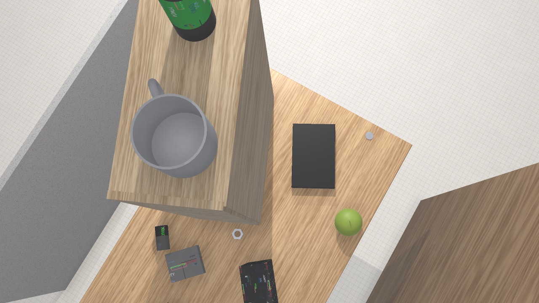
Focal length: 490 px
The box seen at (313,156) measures 109mm across.
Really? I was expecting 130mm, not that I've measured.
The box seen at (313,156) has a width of 109mm.
